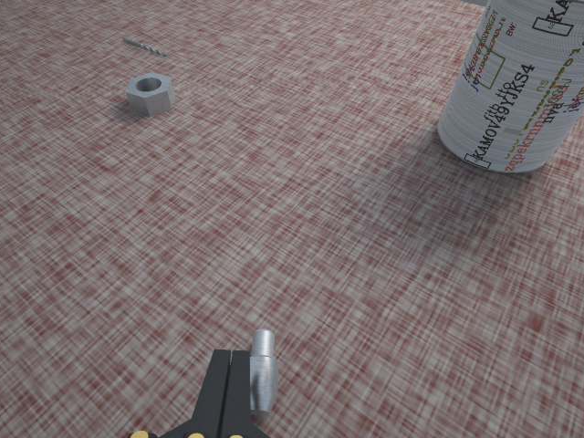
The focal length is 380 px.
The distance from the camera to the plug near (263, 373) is 6.2 in.
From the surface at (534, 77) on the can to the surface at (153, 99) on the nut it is 9.6 in.
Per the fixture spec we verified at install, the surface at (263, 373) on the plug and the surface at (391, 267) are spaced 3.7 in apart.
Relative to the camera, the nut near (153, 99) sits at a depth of 11.1 in.
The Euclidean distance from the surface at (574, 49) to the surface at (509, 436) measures 7.1 in.
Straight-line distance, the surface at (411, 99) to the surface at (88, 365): 11.6 in.
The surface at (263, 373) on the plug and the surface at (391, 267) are 3.7 in apart.
